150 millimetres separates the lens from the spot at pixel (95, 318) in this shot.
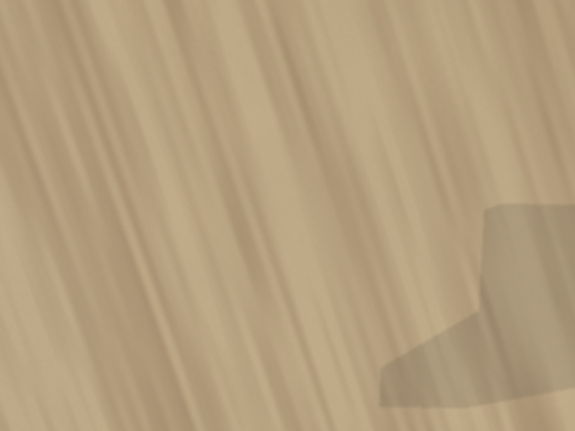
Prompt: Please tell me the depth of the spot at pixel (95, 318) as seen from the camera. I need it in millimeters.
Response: 150

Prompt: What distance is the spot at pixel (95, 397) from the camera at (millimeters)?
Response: 151

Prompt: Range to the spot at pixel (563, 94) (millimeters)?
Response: 149

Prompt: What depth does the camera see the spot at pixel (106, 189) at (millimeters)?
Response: 149

